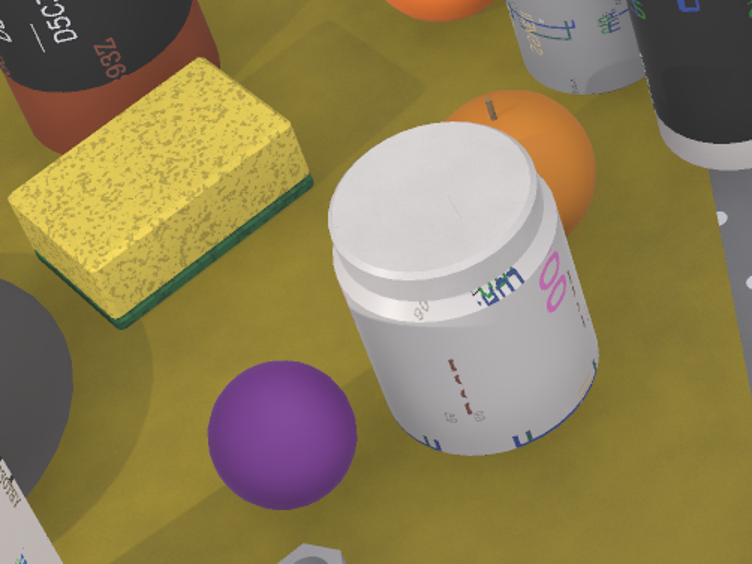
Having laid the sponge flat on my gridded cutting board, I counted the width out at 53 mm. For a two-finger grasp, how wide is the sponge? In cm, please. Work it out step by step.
Actual size = 5.3 cm (given)
No estimate is needed, so the answer is 5.3 cm.
